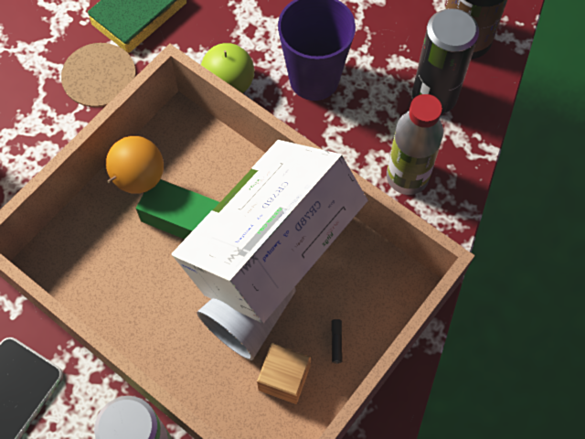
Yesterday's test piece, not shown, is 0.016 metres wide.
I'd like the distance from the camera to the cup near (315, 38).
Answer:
1.018 metres.
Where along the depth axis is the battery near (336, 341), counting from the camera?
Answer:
0.9 metres.
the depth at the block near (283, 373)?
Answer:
0.856 metres.
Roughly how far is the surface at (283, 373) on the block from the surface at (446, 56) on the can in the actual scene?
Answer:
0.362 metres.
